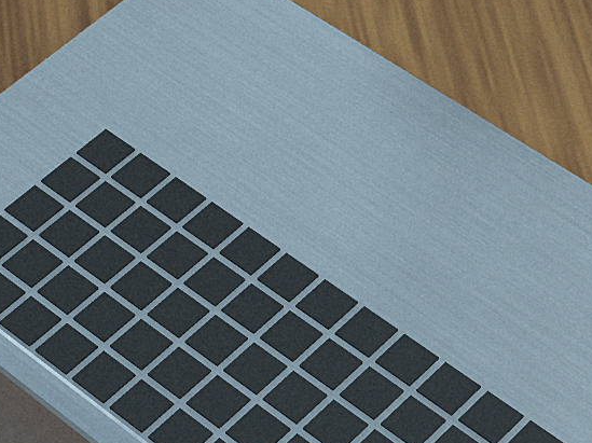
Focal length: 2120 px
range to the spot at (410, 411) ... 73.6 cm
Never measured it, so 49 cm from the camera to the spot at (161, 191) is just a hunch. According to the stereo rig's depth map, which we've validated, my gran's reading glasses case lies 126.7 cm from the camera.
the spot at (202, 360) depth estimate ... 75.4 cm
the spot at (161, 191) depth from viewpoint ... 80.4 cm
